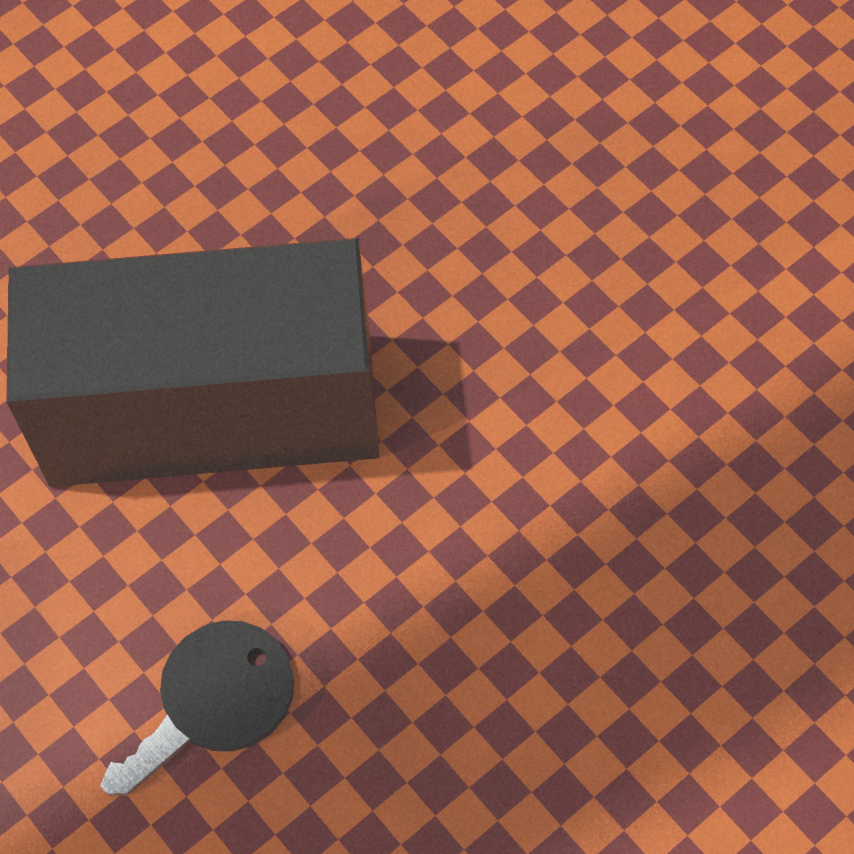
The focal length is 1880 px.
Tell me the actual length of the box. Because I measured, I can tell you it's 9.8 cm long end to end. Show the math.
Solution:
Real span = 9.8 cm (from the question)
No estimate is needed, so the answer is 9.8 cm.
